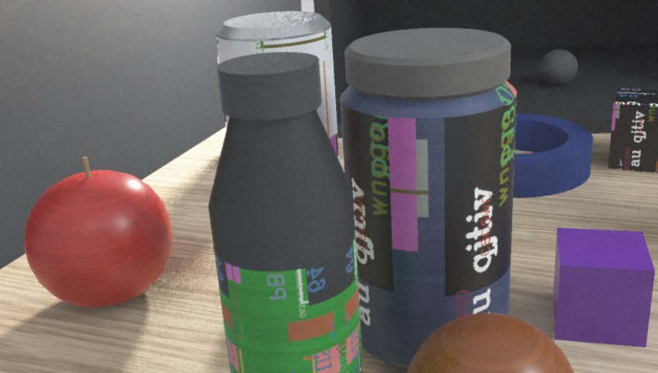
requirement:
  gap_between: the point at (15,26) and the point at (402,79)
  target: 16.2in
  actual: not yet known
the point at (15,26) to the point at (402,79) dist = 22.4in
